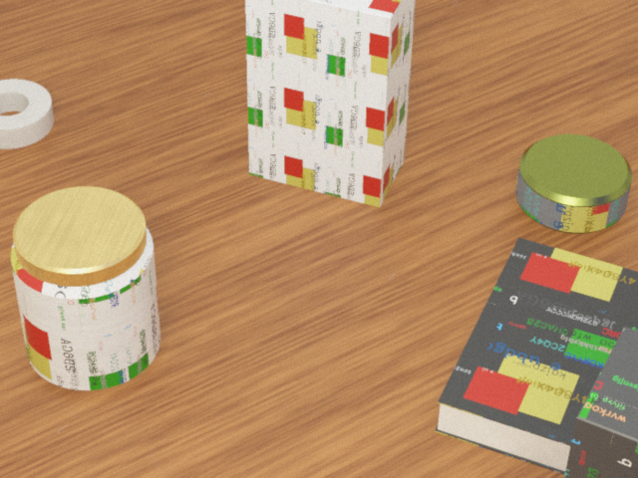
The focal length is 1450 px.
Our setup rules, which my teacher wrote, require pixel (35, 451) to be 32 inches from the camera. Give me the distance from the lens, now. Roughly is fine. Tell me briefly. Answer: Along the camera's viewing axis, pixel (35, 451) is 36 inches out.
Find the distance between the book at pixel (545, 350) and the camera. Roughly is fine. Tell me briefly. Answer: Measured from the camera, the book at pixel (545, 350) is 37 inches away.
